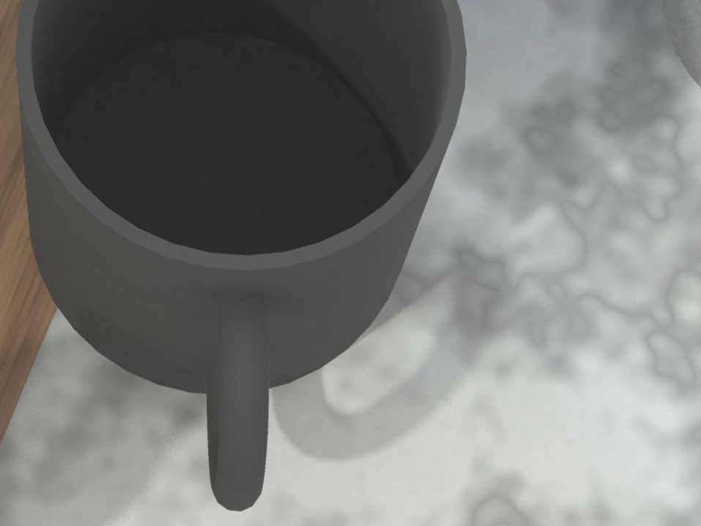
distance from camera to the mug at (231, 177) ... 689 mm
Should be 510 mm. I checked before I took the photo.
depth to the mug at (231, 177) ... 510 mm
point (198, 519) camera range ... 498 mm
